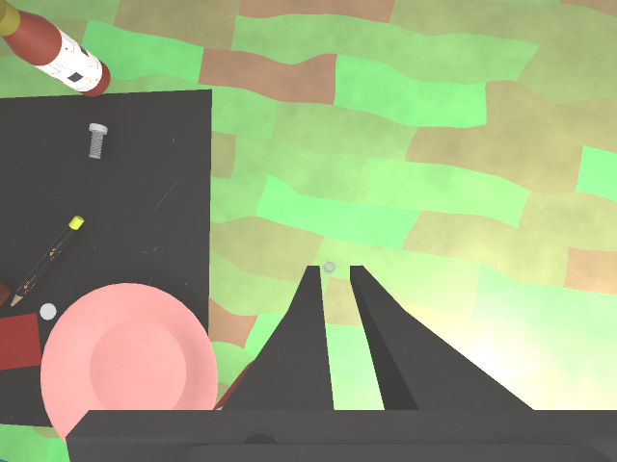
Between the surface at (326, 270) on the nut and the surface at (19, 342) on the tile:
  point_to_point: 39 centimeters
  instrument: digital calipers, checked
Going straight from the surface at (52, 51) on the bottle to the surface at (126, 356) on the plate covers 34 centimeters.
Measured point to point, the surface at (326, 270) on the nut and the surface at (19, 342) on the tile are 39 centimeters apart.
